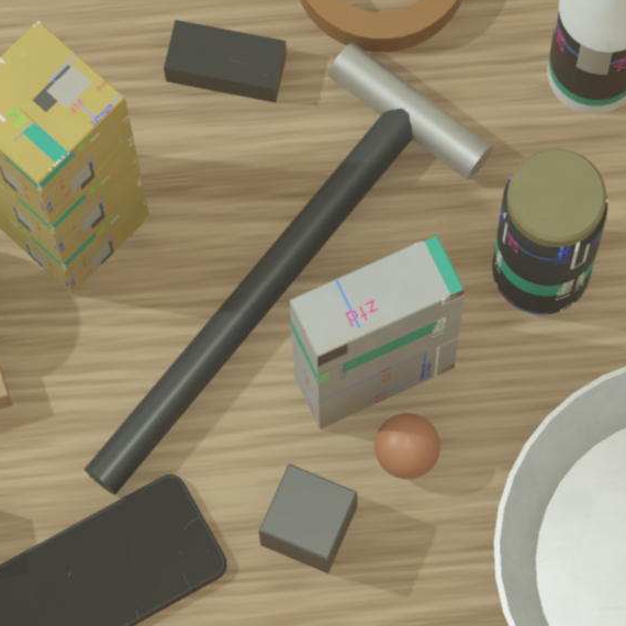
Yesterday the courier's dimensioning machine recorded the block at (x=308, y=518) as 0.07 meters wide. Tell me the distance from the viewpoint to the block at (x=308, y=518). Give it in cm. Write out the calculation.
Actual span ~ 7.0 cm (from the question)
Edge pixels: (271, 502), (345, 534)
Span in pixels = sqrt((345 - 271)**2 + (534 - 502)**2) = 81 px
Focal length ~ 3010 px
Depth = focal length * actual span / span in pixels = 3010 * 7.0 / 81 = 260.1 cm
